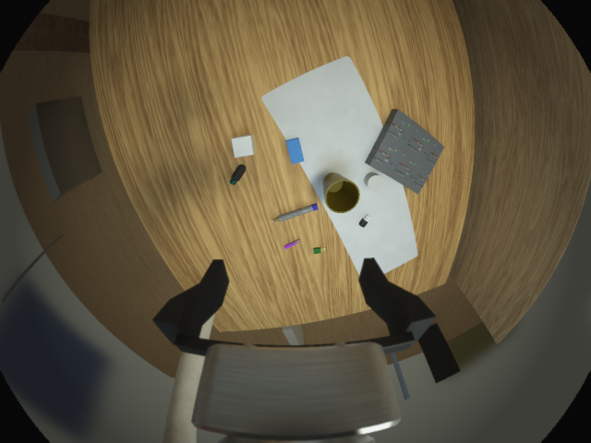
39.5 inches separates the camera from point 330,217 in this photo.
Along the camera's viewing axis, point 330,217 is 39.5 inches out.
